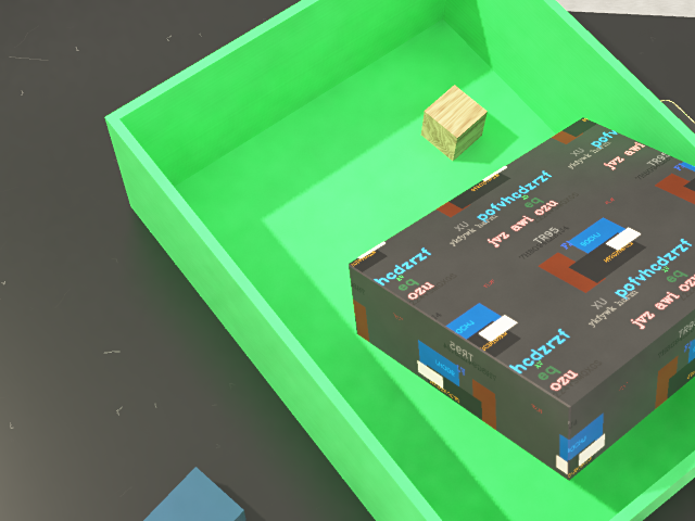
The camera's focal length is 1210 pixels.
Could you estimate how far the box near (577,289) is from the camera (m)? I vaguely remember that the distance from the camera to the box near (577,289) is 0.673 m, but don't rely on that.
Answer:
About 0.692 m.
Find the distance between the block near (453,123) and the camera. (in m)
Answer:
About 0.886 m.
